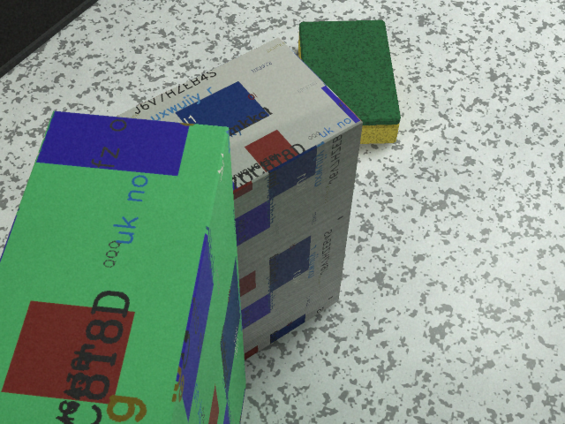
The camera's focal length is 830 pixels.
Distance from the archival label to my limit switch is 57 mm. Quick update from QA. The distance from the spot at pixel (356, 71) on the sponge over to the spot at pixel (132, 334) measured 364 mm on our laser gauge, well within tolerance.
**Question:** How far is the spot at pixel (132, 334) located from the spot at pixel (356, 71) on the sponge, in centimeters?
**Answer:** 36.4 centimeters

